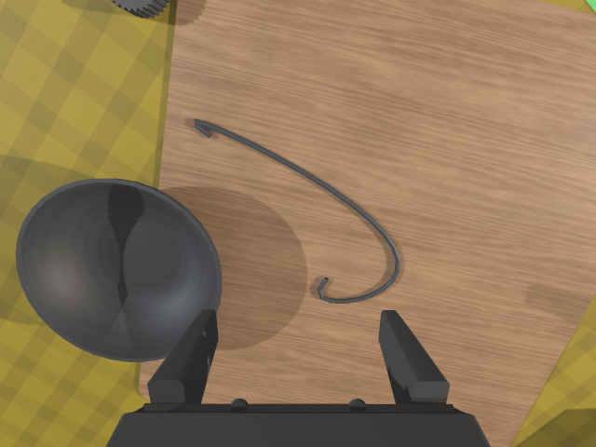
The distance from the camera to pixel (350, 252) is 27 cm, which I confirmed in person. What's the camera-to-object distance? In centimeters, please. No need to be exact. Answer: 27 cm.
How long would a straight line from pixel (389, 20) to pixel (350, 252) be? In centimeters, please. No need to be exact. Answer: 16 cm.
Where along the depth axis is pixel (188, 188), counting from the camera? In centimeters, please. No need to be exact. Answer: 25 cm.
